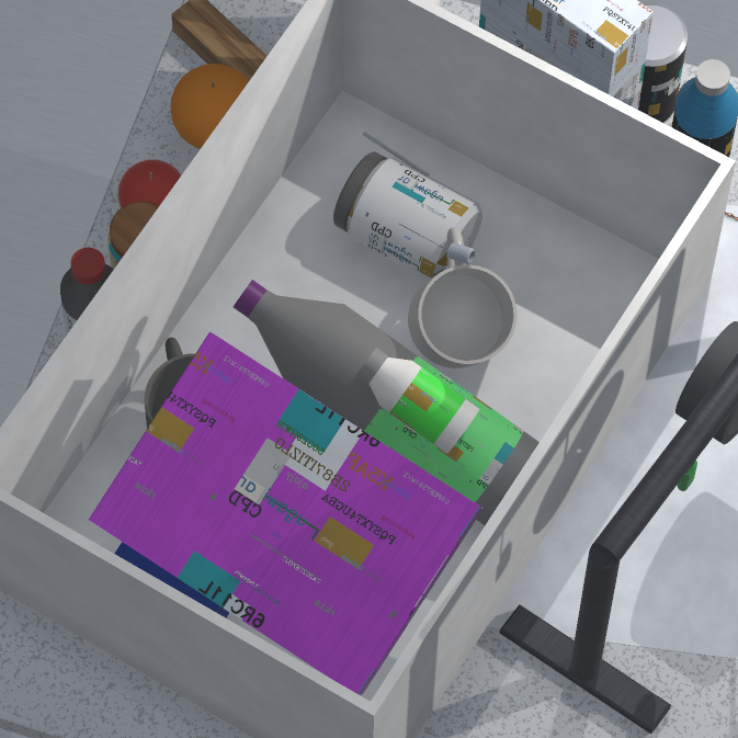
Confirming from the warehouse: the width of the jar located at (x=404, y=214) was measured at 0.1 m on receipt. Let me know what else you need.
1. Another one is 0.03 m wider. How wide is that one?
That comes to 0.13 m.
